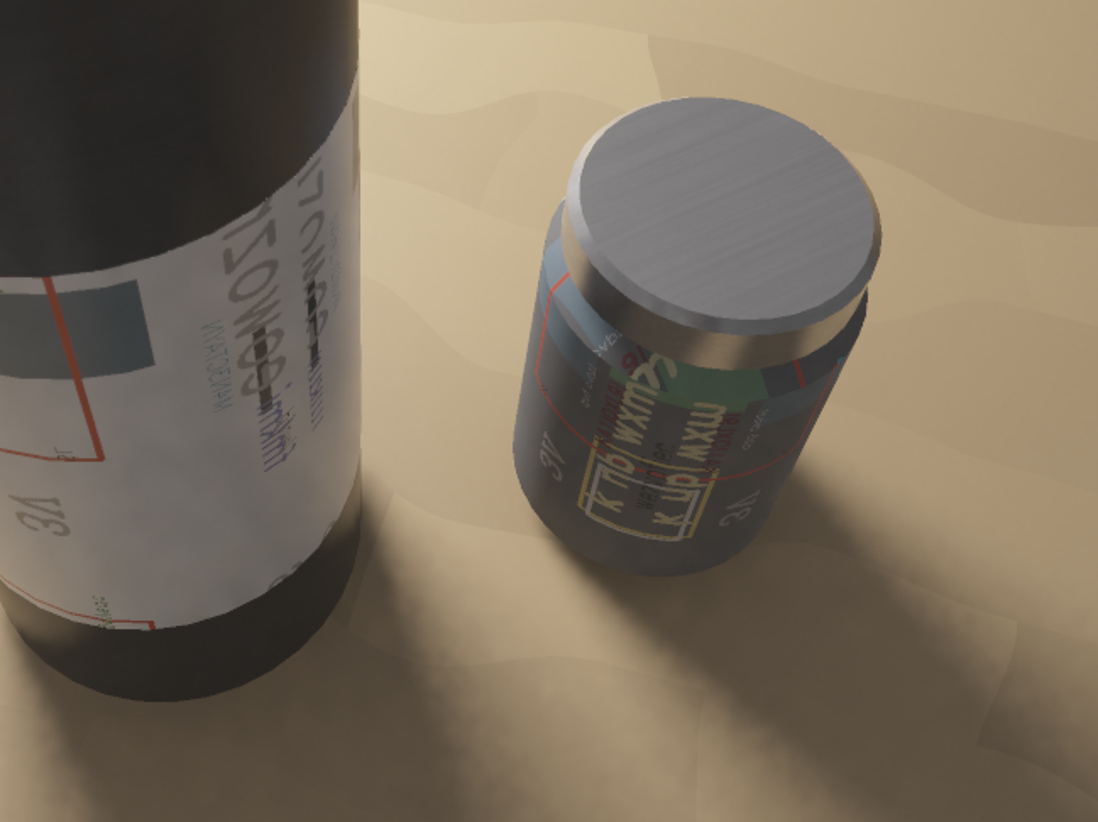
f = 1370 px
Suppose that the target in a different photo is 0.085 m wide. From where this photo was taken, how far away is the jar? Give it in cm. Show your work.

Physical size ~ 5.8 cm
Edge pixels: (540, 277), (827, 394)
Size in pixels = sqrt((827 - 540)**2 + (394 - 277)**2) = 310 px
Distance = focal length * physical size / size in pixels = 1370 * 5.8 / 310 = 25.6 cm
